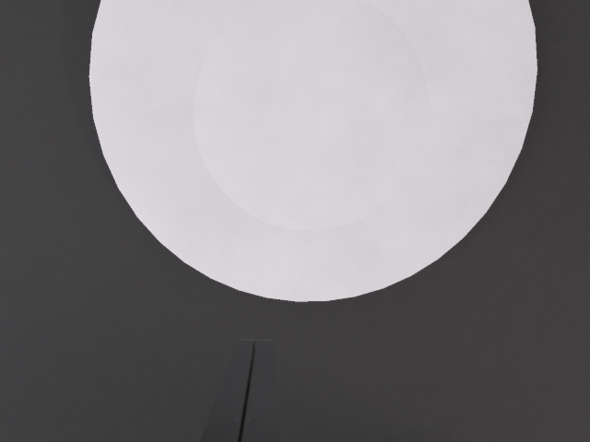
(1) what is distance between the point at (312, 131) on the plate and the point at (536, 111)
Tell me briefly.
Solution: Close to 134 millimetres.
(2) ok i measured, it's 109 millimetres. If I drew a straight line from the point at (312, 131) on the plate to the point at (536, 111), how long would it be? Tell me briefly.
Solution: Straight line: 109 millimetres.
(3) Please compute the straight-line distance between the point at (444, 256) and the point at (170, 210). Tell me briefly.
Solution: 158 millimetres
